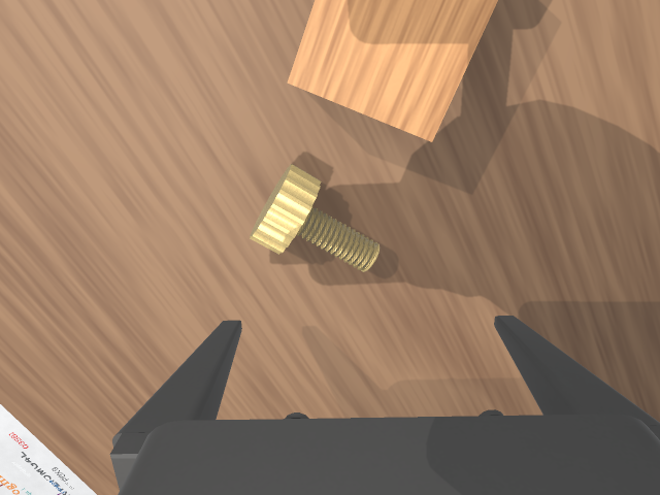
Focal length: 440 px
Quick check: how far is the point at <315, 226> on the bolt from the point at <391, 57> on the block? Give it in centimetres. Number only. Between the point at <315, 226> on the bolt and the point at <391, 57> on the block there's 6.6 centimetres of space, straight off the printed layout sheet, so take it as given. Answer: 6.6
